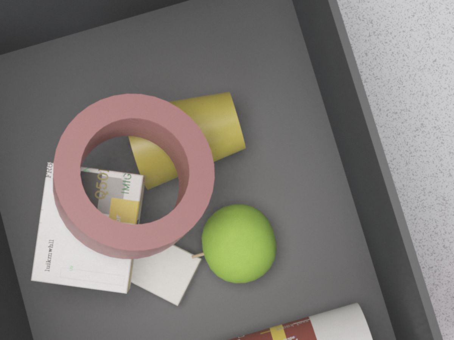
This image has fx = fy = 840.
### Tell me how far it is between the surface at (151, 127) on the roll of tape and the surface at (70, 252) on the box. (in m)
0.112

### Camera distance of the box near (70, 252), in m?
0.622

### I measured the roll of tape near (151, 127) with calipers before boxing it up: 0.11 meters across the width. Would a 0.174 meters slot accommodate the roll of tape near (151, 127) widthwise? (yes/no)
Yes.

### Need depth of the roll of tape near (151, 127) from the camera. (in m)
0.599

